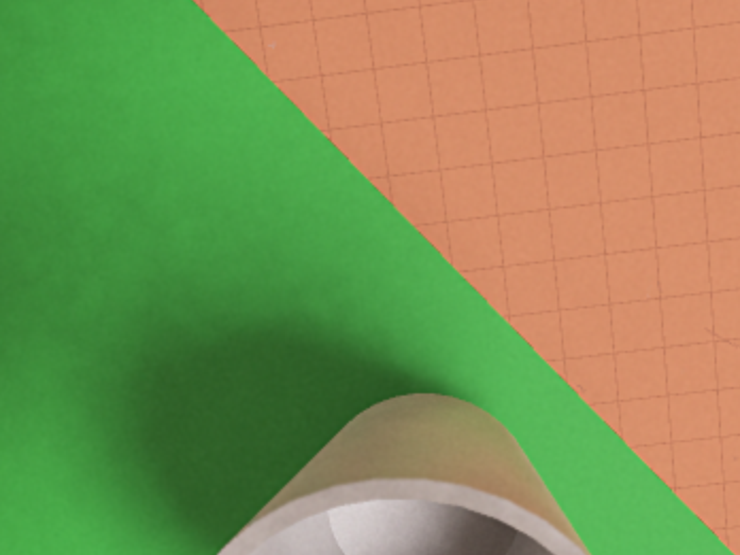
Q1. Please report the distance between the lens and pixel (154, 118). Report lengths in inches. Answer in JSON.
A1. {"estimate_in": 8.7}

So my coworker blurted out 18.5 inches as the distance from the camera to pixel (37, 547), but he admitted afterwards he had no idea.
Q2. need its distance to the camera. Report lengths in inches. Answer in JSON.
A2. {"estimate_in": 9.3}

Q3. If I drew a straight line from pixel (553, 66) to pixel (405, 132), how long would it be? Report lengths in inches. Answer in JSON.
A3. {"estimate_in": 1.3}

